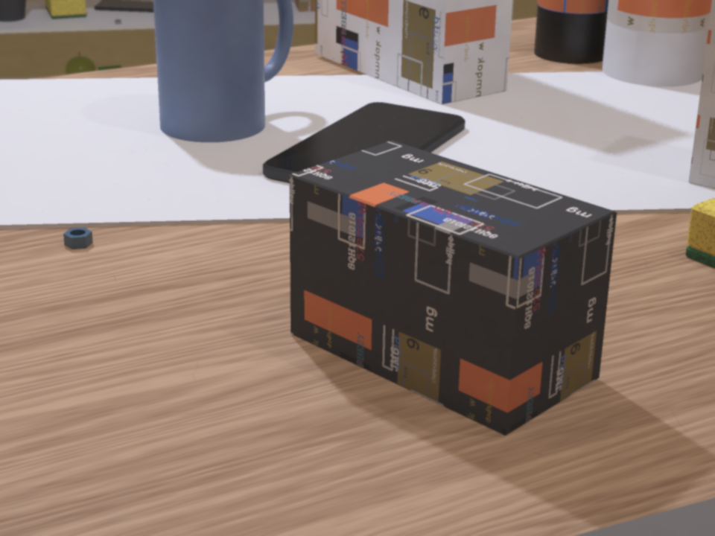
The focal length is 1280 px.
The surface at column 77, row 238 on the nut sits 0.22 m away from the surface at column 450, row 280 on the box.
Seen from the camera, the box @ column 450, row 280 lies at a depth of 0.45 m.
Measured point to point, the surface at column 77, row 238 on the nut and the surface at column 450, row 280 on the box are 0.22 m apart.
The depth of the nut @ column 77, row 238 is 0.6 m.
